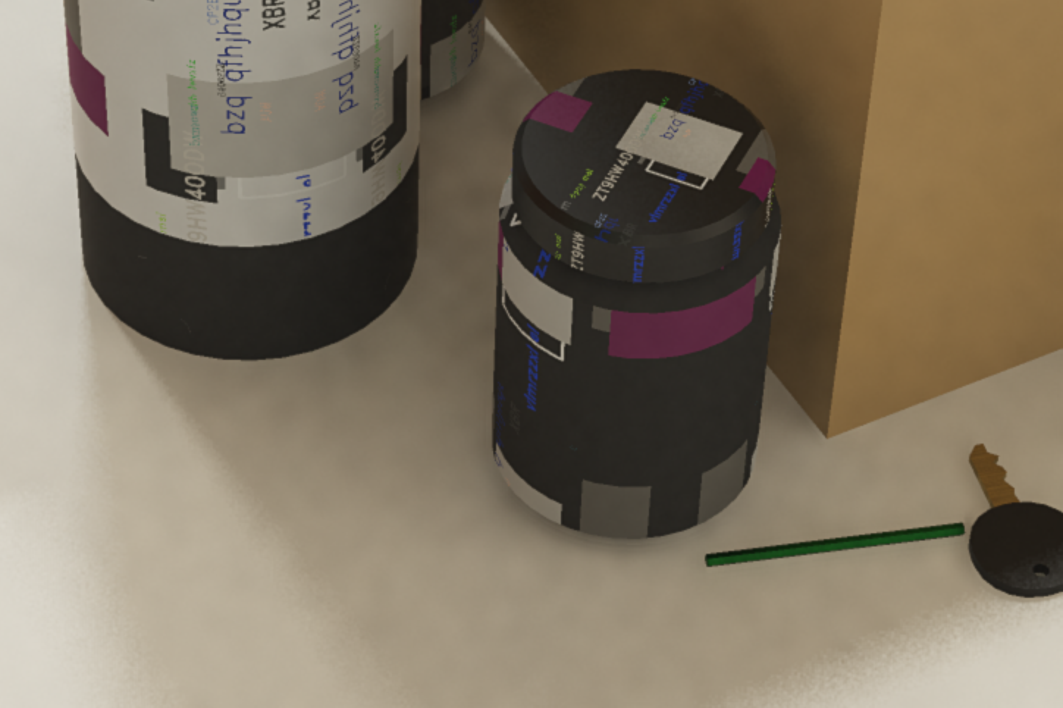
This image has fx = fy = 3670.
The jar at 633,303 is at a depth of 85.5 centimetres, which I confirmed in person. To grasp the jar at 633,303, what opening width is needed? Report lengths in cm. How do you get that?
Distance from the camera ≈ 85.5 cm (from the question)
Endpoints: (497, 299), (772, 308)
Span in the image = √((772 - 497)² + (308 - 299)²) = 275 px
Actual span = distance from the camera · span in the image / focal length = 85.5 · 275 / 3670 = 6.4 cm
